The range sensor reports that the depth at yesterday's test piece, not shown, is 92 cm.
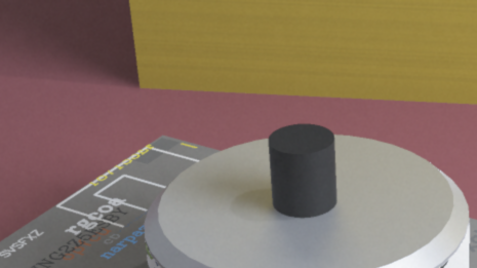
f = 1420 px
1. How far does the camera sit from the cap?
35.4 cm
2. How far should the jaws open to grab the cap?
1.6 cm
